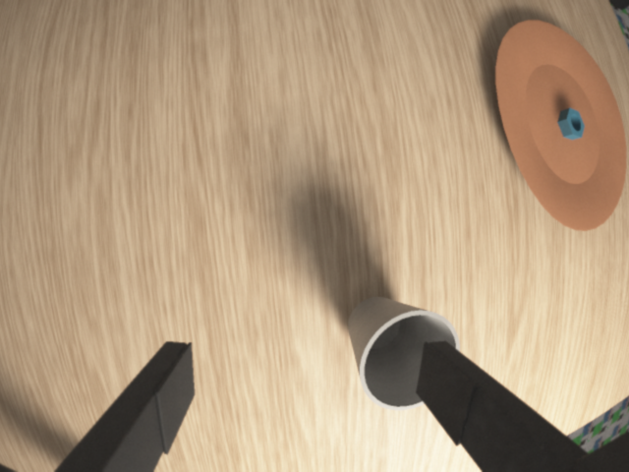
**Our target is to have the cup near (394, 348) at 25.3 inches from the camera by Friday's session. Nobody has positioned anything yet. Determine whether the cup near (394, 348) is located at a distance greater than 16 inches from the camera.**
no

